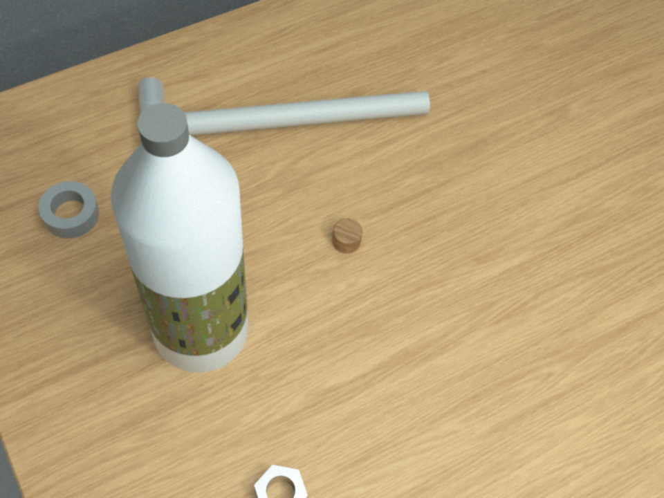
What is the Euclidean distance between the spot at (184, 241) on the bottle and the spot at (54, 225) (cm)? 29.8 cm
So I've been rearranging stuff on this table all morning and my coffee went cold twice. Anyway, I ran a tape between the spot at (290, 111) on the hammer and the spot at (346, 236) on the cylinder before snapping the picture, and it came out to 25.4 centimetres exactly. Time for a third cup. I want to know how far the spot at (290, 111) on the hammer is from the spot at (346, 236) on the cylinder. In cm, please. No need to estimate: it's 25.4 cm.
